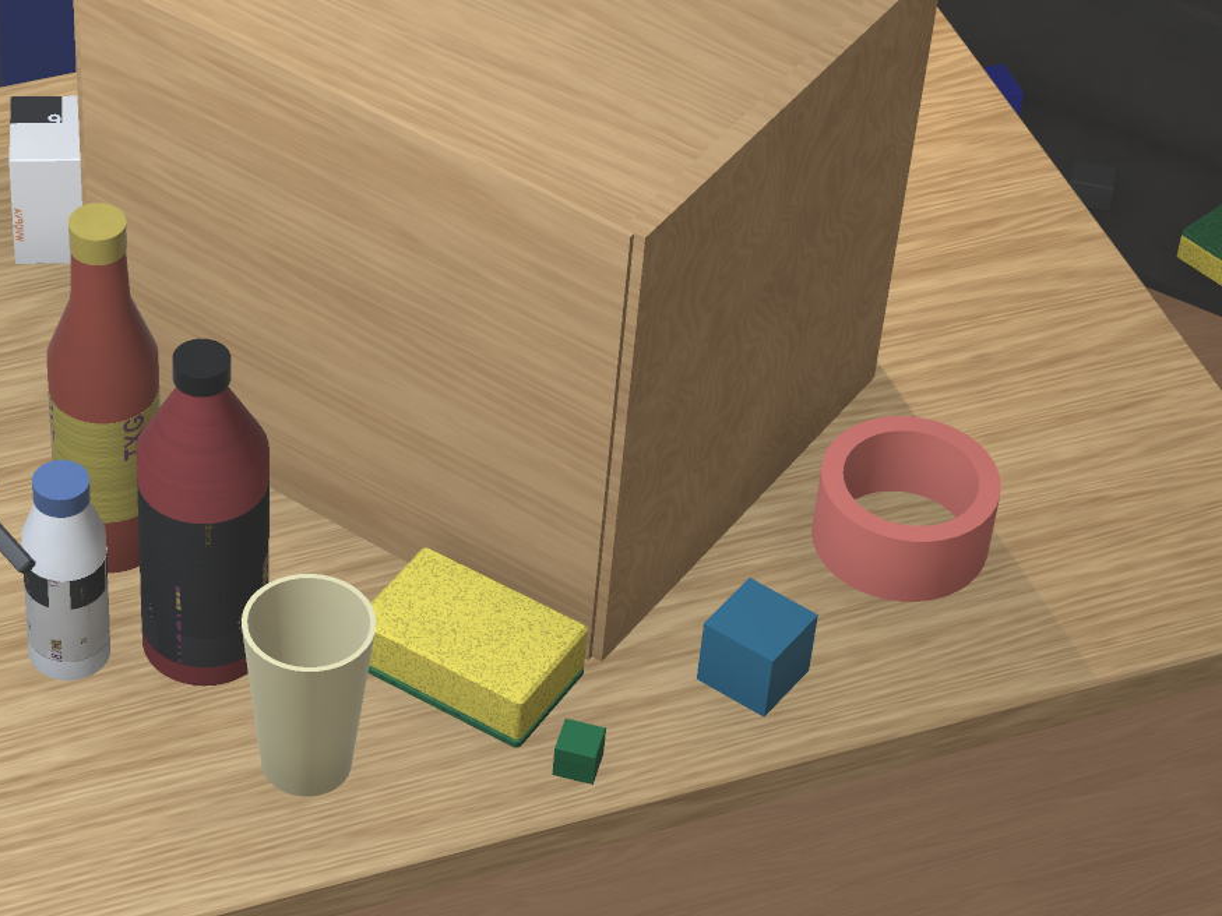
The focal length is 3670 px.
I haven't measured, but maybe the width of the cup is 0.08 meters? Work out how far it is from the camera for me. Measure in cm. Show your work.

Real size ≈ 5.9 cm
Edges: (250, 685), (365, 685)
Size in pixels = 365 - 250 = 115 px
Distance from the camera = focal length * real size / size in pixels = 3670 * 5.9 / 115 = 188.3 cm
